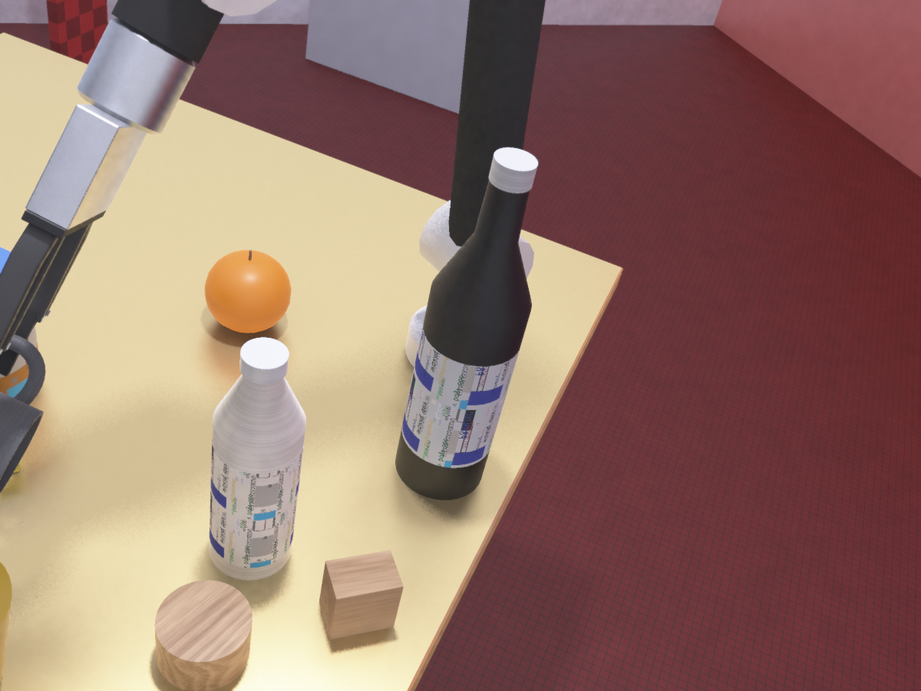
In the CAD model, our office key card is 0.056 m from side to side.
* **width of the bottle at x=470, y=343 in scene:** 0.074 m
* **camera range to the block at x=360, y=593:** 0.655 m
